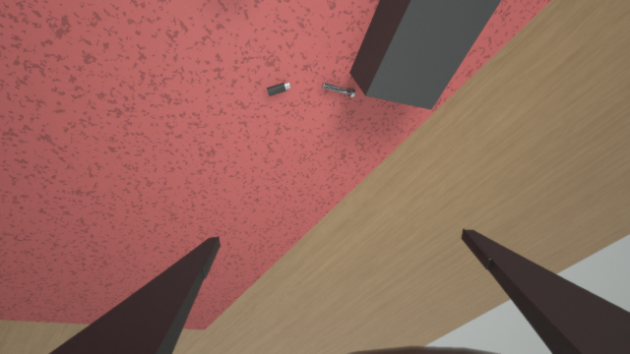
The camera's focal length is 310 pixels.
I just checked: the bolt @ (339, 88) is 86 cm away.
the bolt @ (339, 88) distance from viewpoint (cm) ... 86
